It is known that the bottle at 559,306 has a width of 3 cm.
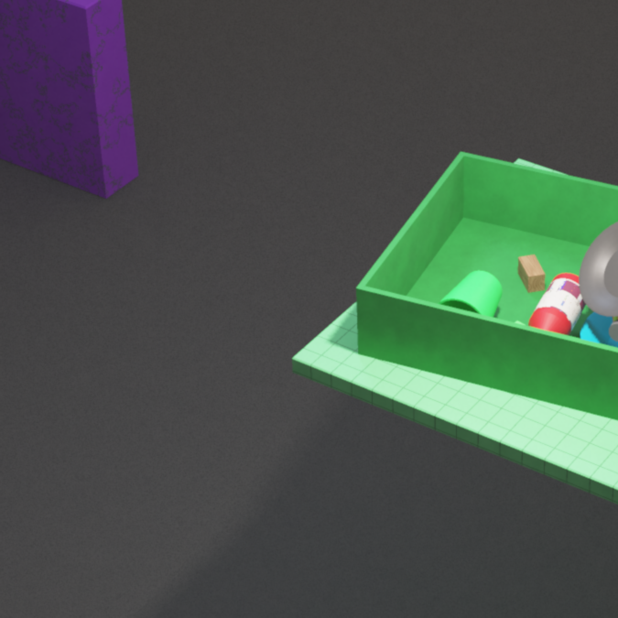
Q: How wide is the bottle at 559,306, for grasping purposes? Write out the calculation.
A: True size ~ 3.0 cm (given)
No estimate is needed, so the answer is 3.0 cm.
